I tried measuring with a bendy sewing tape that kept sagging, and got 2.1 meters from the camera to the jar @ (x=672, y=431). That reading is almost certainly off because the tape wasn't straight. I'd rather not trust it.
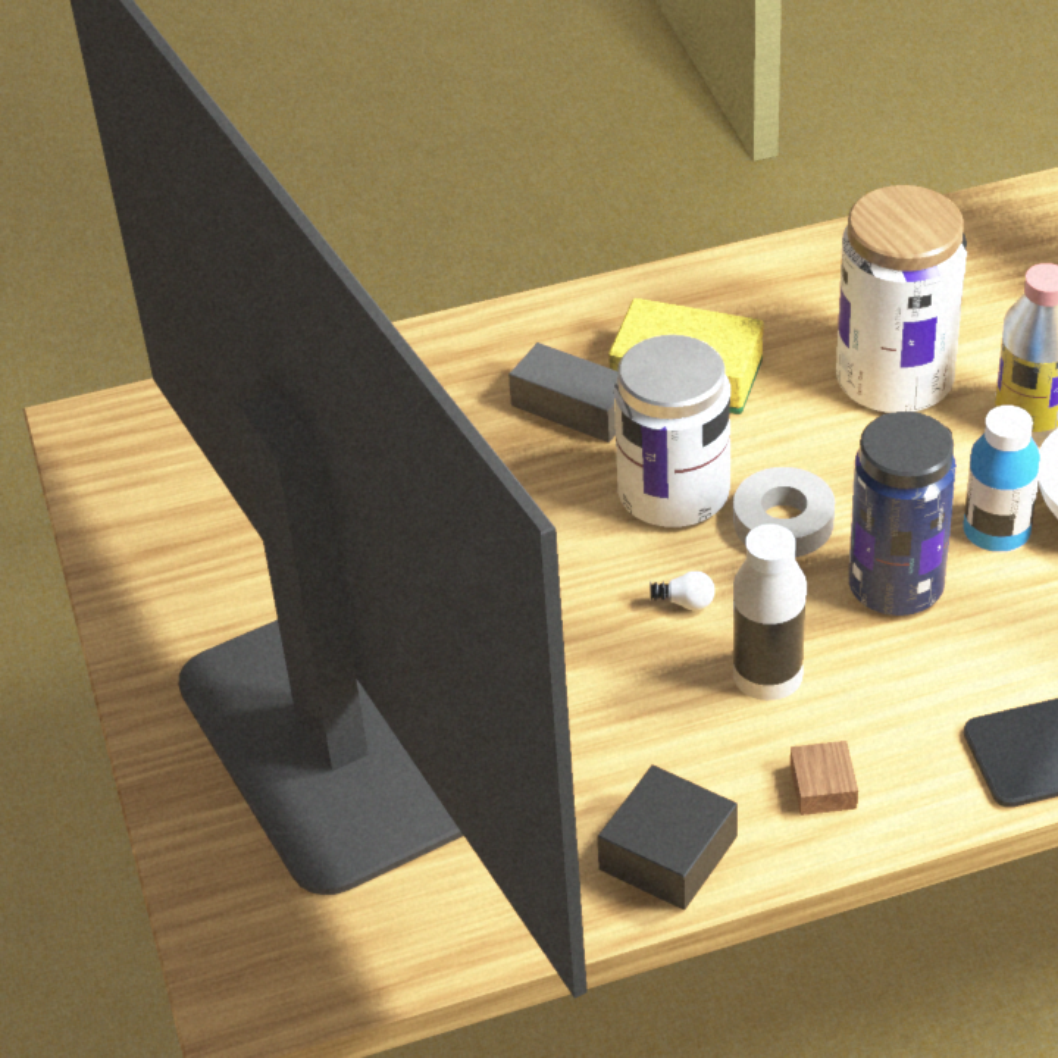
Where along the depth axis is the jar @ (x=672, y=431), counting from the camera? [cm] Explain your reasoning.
Physical size ≈ 13.2 cm
Edge pixels: (672, 335), (672, 526)
Size in pixels = 526 − 335 = 191 px
Focal length ≈ 2500 px
Distance = focal length × physical size ÷ size in pixels = 2500 × 13.2 ÷ 191 = 172.8 cm
